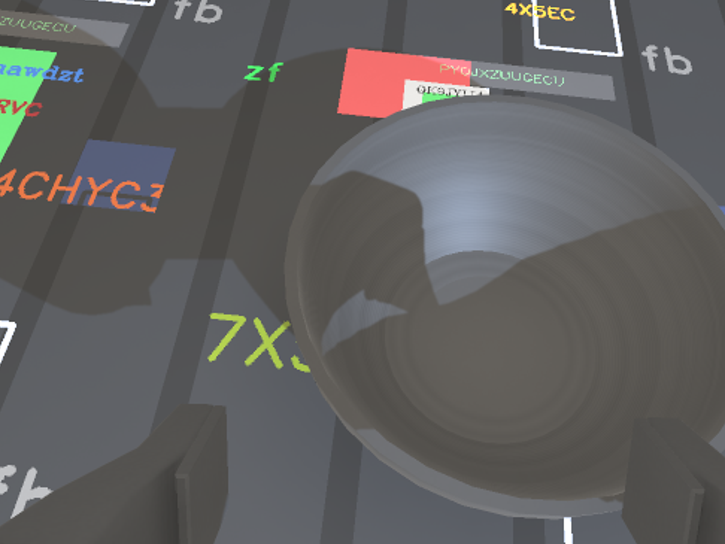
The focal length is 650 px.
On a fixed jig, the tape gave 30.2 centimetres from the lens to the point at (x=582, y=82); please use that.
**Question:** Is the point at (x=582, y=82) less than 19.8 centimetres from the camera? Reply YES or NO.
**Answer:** NO

